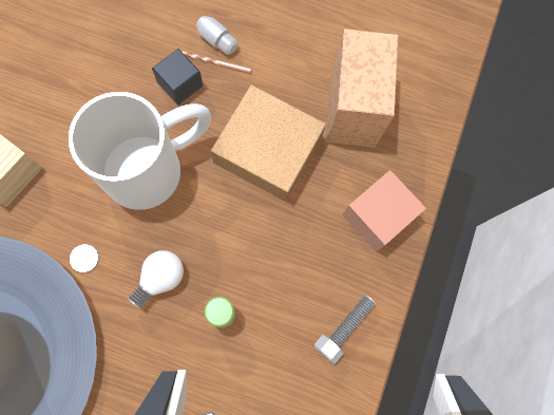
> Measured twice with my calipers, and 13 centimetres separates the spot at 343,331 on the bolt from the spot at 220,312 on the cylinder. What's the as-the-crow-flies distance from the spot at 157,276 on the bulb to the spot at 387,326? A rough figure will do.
about 25 centimetres
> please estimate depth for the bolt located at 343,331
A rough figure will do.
about 56 centimetres
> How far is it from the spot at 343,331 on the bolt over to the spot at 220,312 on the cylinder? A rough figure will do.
13 centimetres
